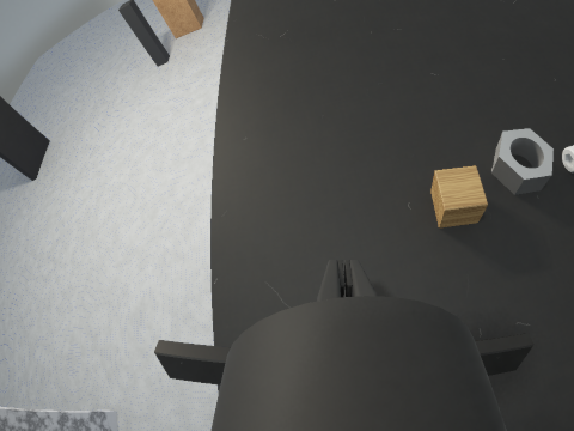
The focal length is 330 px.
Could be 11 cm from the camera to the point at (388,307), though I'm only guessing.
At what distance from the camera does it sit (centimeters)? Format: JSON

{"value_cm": 6.5}

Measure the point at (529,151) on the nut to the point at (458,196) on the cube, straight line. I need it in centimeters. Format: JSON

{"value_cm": 7.9}

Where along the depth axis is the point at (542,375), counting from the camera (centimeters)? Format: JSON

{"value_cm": 12.8}

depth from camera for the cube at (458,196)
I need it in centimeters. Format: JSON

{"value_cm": 16.3}

